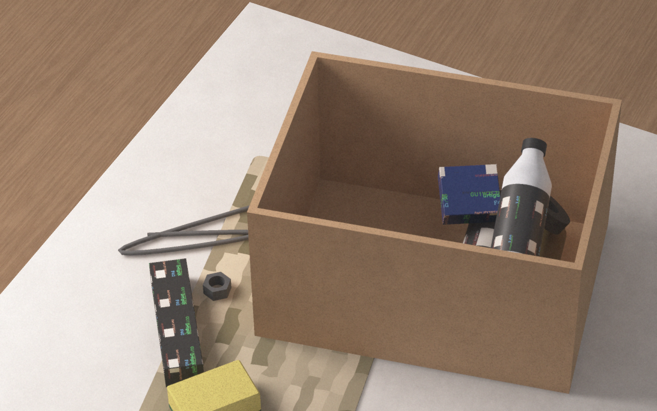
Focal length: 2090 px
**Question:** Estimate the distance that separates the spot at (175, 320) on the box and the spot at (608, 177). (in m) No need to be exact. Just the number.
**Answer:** 0.6

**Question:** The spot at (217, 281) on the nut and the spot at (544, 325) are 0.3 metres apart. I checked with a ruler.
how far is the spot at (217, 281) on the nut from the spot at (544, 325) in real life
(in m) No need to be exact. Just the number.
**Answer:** 0.3

